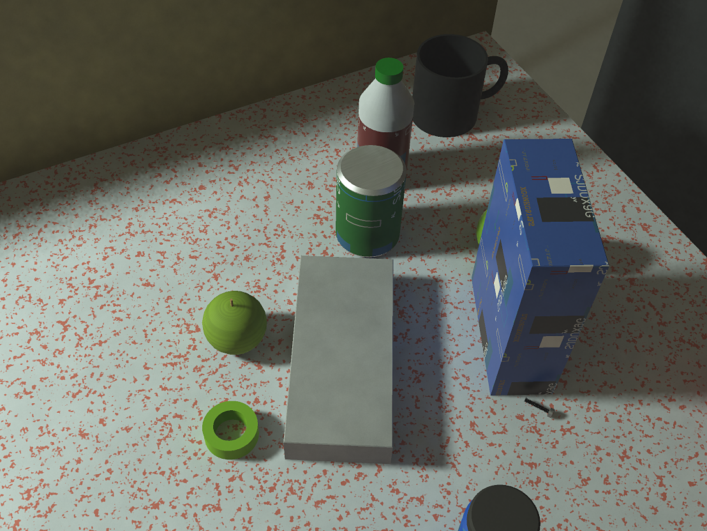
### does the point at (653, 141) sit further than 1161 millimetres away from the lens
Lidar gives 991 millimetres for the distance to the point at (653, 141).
Nope.

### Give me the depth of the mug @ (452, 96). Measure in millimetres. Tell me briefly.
The camera is 731 millimetres from the mug @ (452, 96).

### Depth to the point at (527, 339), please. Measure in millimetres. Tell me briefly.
Depth: 545 millimetres.

